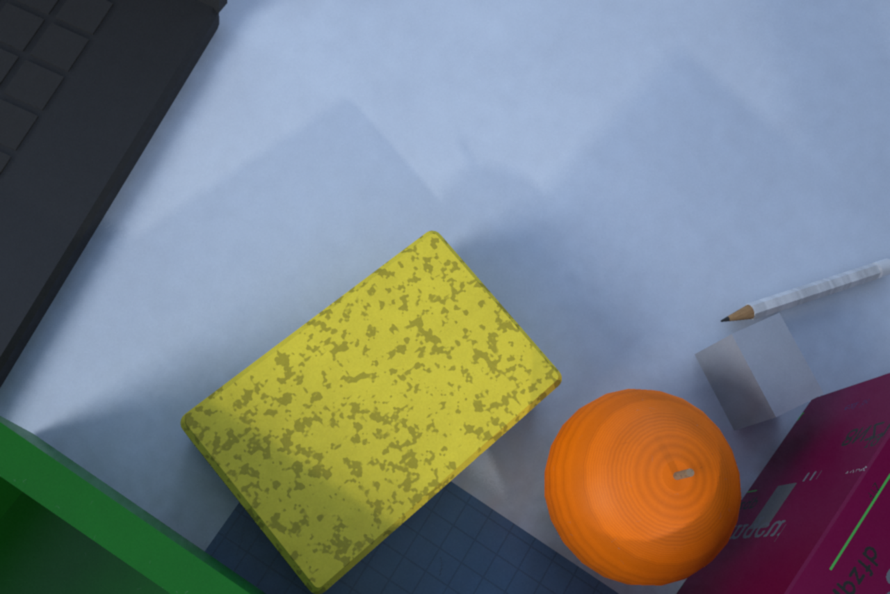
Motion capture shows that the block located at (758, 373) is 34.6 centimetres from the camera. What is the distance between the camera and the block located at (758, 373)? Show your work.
Depth ≈ 34.6 cm (given)
There's nothing to calculate: the depth is 34.6 cm.
